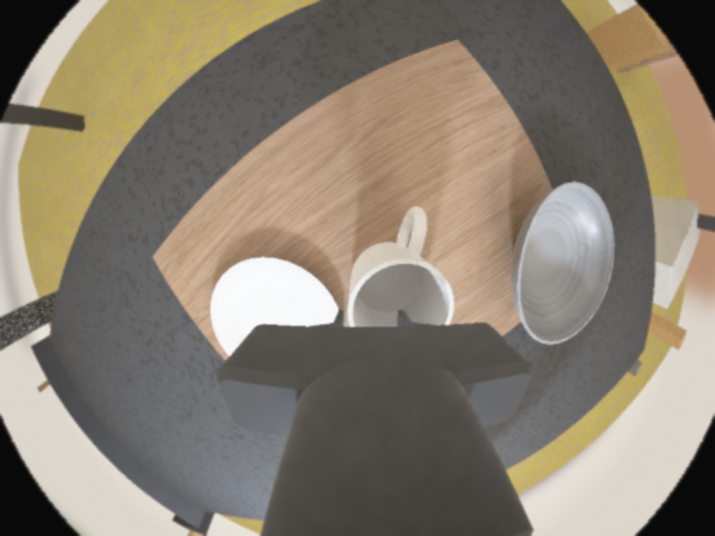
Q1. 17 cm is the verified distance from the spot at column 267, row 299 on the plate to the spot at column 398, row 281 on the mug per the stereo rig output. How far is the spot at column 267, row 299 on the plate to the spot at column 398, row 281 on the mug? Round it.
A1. 17 cm.

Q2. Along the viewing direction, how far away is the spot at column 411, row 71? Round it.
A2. Roughly 23 cm.

